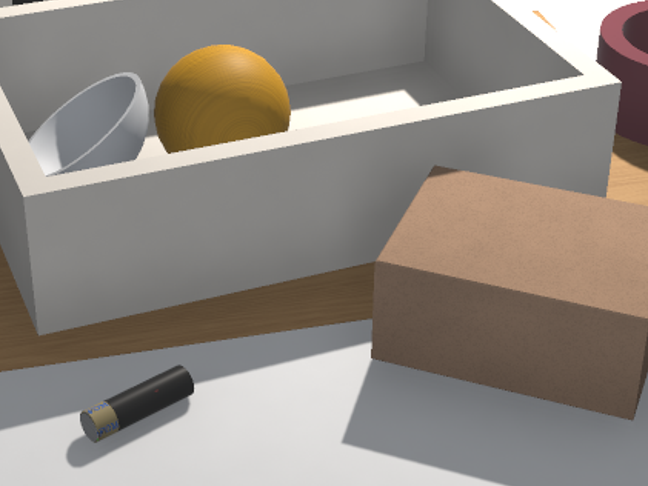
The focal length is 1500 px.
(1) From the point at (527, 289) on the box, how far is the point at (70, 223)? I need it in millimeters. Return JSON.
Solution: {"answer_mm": 202}
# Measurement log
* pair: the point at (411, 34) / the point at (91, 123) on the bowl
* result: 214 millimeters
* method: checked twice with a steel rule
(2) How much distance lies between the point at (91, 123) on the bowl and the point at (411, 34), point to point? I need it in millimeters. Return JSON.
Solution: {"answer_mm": 214}
